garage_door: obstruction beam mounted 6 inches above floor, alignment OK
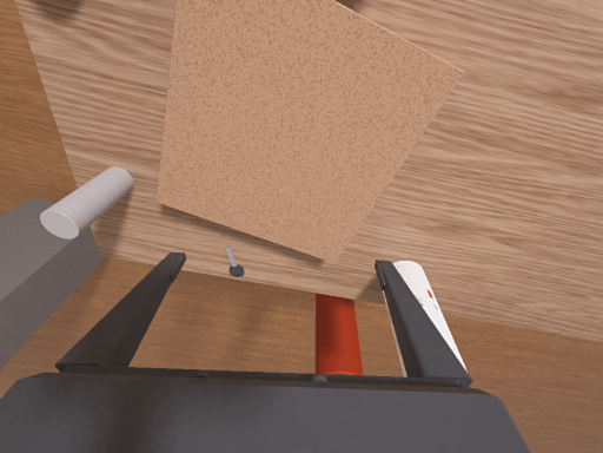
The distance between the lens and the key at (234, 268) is 14 inches.
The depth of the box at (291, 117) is 8 inches.
